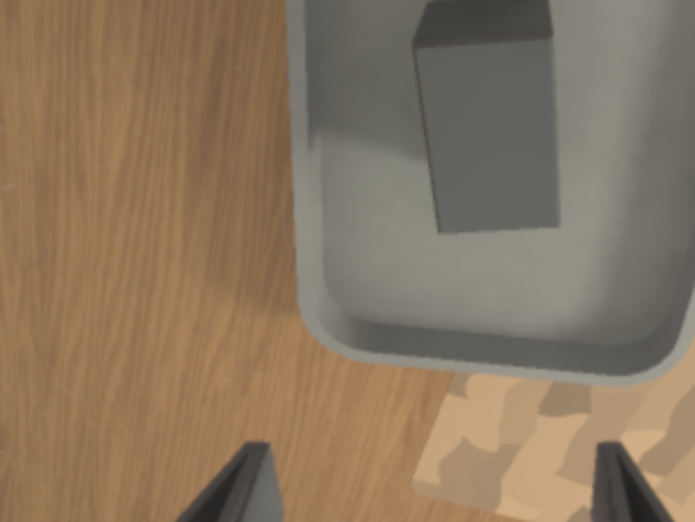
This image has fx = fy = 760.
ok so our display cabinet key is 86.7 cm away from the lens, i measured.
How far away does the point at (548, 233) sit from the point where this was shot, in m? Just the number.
0.318
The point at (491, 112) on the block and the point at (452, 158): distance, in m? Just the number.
0.021
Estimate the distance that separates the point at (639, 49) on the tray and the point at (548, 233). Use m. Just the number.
0.087
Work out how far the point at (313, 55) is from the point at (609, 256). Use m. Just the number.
0.149
